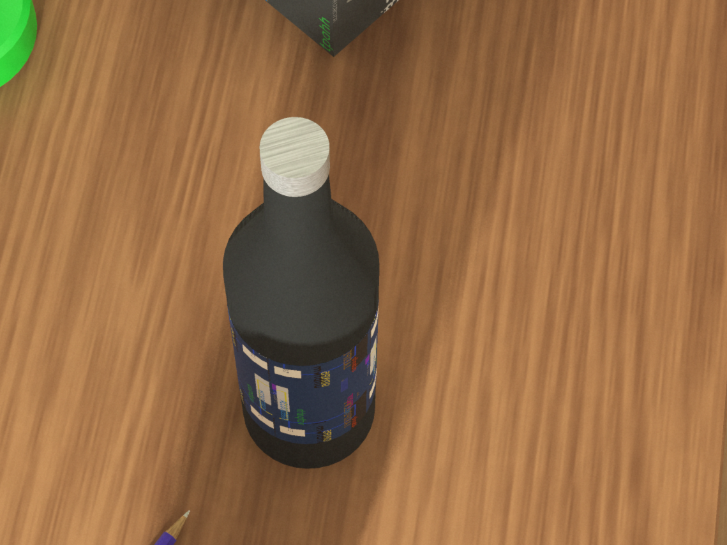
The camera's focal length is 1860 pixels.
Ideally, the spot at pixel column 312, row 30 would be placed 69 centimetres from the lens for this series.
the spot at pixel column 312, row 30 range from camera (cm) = 116.3
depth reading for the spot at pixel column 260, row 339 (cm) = 89.9
